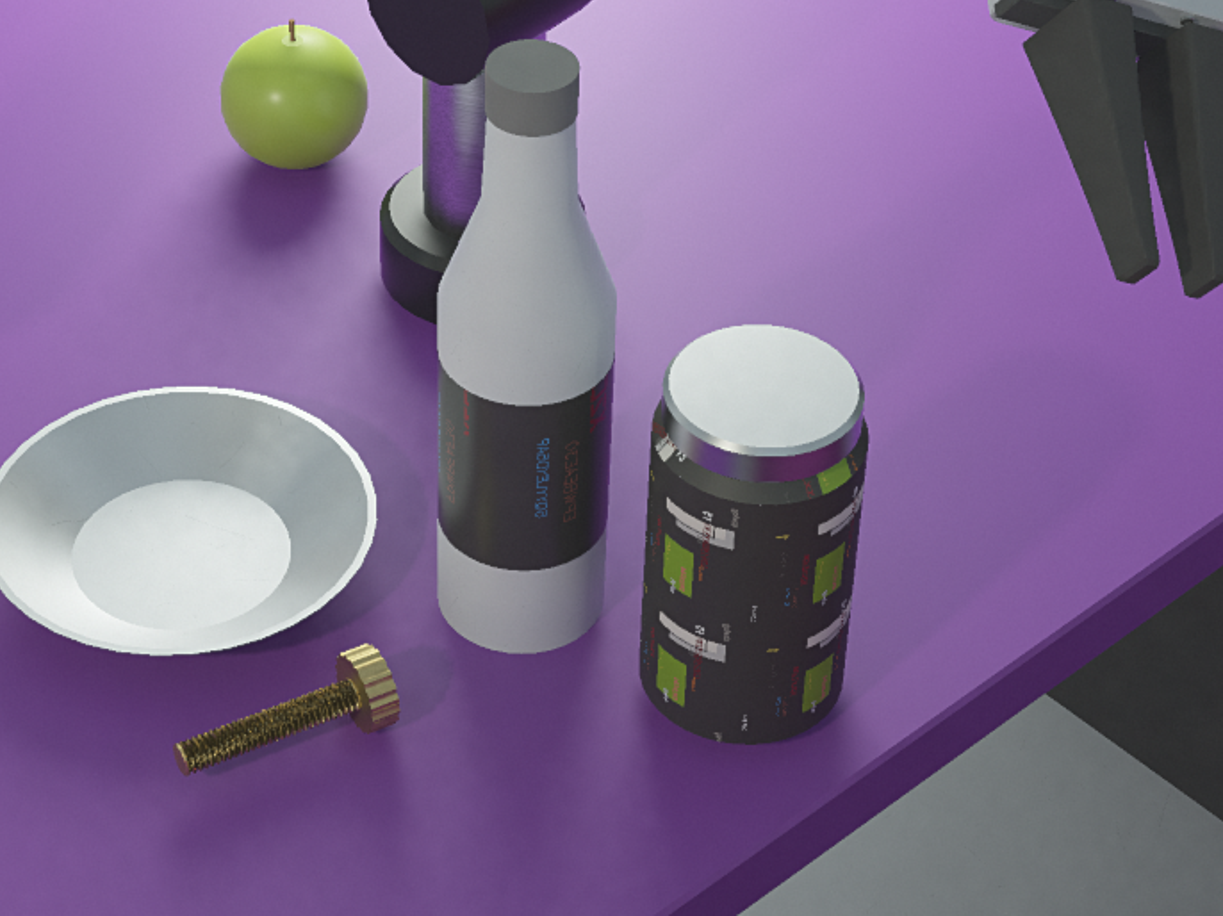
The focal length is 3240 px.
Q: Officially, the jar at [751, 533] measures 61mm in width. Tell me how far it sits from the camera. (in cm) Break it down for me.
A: Physical span ≈ 6.1 cm (as stated)
Edge pixels: (646, 523), (857, 545)
Apparent span = √((857 - 646)² + (545 - 523)²) = 212 px
Distance from the camera = focal length × physical span / apparent span = 3240 × 6.1 / 212 = 93.2 cm
